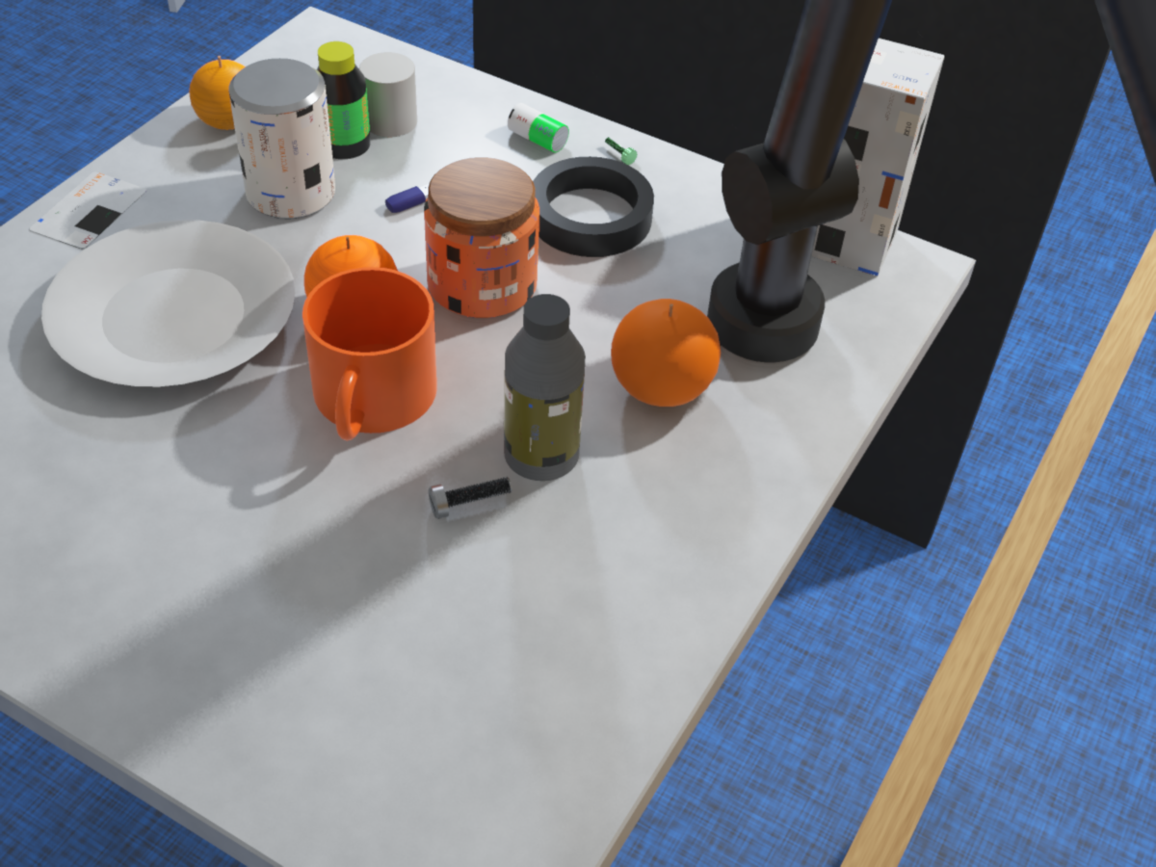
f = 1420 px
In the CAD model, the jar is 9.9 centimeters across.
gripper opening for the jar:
9.9 centimeters
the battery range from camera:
145.4 centimeters
